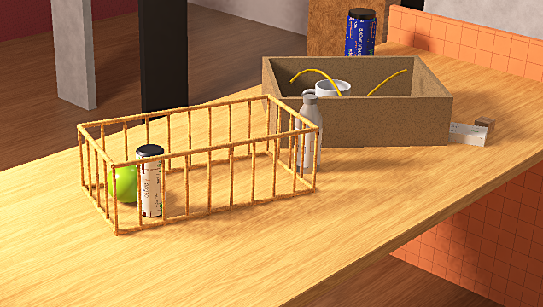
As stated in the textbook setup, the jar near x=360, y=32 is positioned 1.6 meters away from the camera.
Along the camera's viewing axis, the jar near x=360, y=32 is 1.6 meters out.
